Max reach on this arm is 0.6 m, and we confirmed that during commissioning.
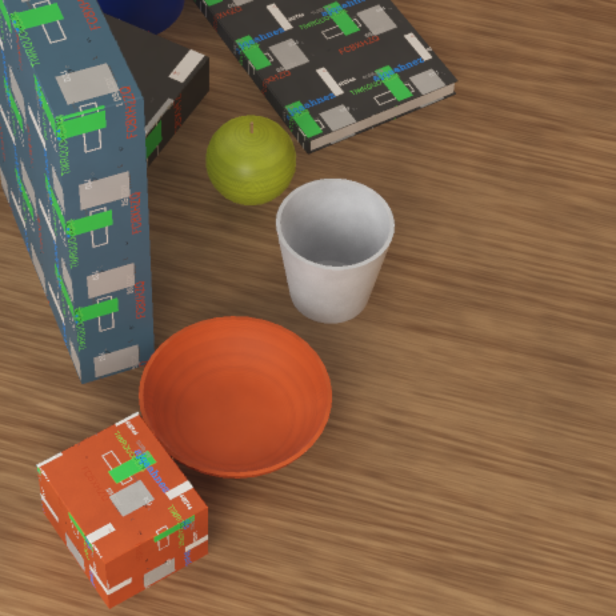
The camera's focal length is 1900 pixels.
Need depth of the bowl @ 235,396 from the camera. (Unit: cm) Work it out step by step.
True span ≈ 12.9 cm
Opposite edges: (165, 449), (307, 342)
Span in the image = √((307 - 165)² + (449 - 342)²) = 178 px
Depth = focal length · true span / span in the image = 1900 · 12.9 / 178 = 137.7 cm
